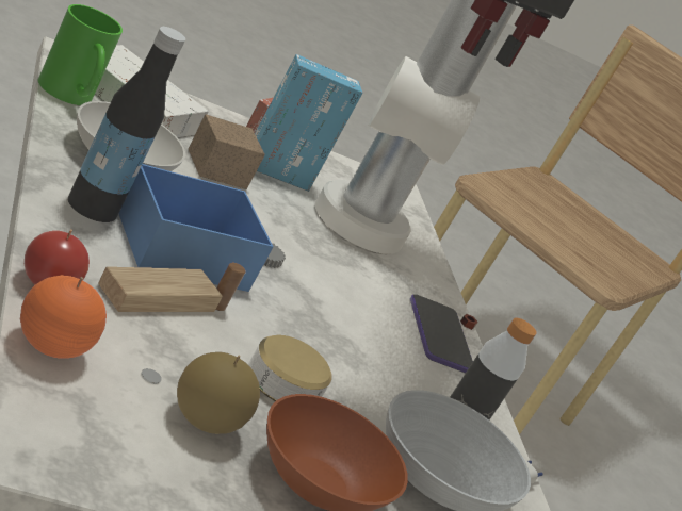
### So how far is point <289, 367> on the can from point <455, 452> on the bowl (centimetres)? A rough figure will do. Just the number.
21

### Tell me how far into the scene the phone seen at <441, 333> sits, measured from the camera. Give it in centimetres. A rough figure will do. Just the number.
158

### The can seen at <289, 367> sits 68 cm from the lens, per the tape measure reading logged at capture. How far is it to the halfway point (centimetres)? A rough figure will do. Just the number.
34

